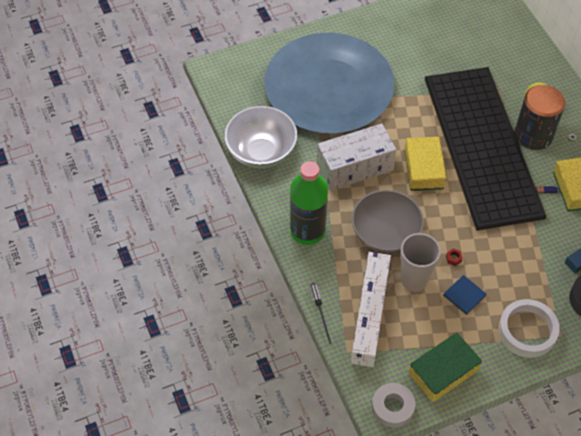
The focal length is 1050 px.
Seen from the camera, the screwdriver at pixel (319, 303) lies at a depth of 1.8 meters.
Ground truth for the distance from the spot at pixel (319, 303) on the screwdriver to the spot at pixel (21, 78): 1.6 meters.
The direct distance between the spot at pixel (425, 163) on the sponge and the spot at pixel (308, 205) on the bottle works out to 0.29 meters.
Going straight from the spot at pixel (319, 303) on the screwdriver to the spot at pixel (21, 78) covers 1.6 meters.
